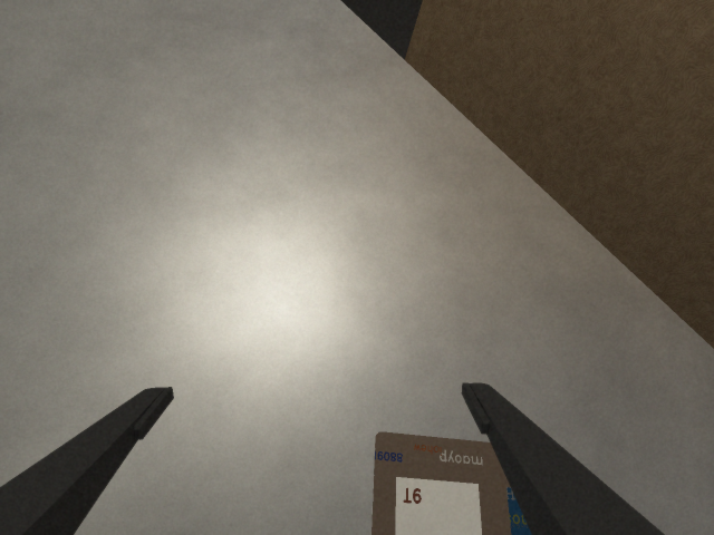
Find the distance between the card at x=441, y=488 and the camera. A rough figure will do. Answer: The camera depth at the card at x=441, y=488 is 0.2 m.
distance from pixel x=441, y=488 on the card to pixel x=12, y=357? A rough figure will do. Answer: The Euclidean distance from pixel x=441, y=488 on the card to pixel x=12, y=357 measures 0.23 m.
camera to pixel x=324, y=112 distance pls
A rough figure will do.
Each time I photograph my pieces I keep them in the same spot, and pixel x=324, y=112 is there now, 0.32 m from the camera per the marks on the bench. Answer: In camera coordinates, pixel x=324, y=112 has a depth of 0.32 m.
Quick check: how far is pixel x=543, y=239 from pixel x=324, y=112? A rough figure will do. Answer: The direct distance between pixel x=543, y=239 and pixel x=324, y=112 works out to 0.21 m.
